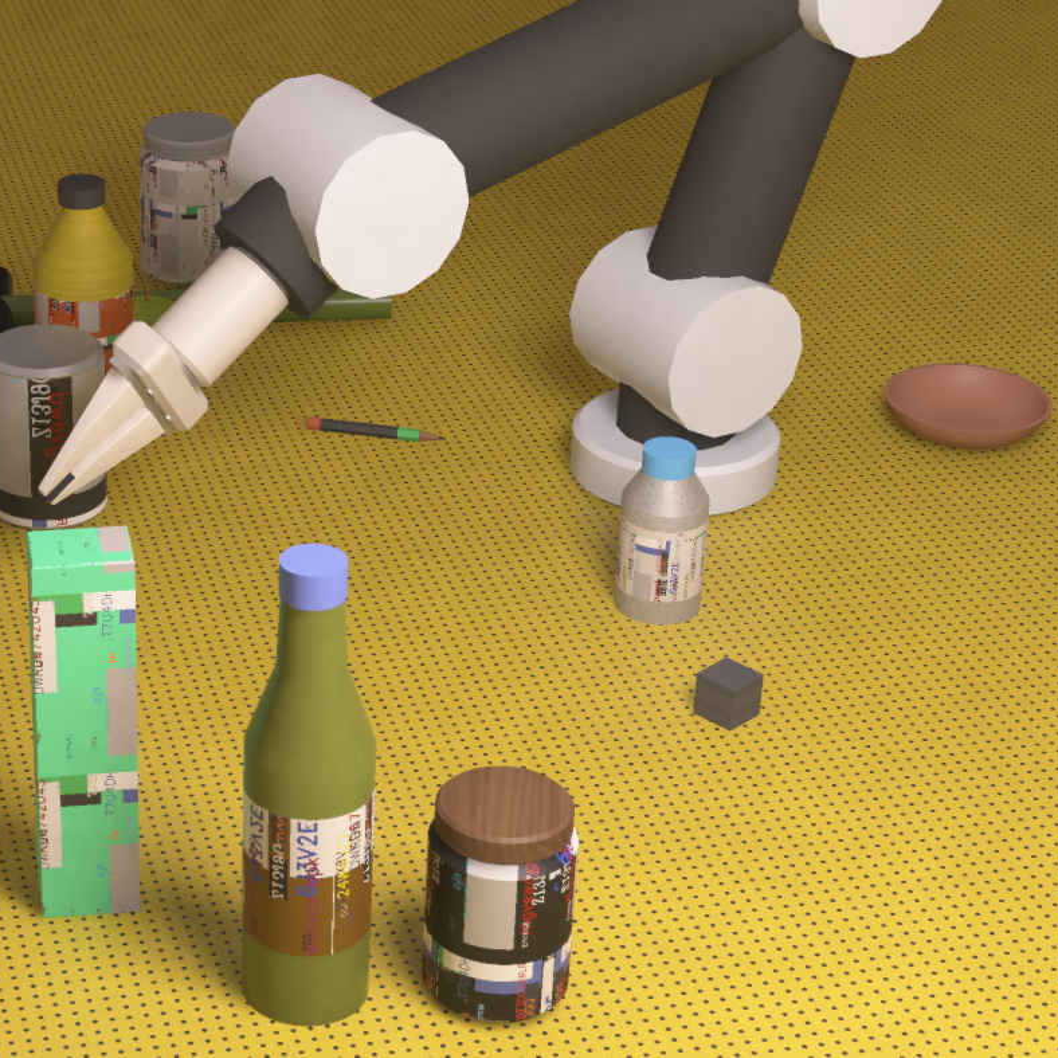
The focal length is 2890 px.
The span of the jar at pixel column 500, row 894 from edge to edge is 0.07 m.
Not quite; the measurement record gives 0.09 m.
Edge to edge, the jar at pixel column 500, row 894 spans 0.09 m.
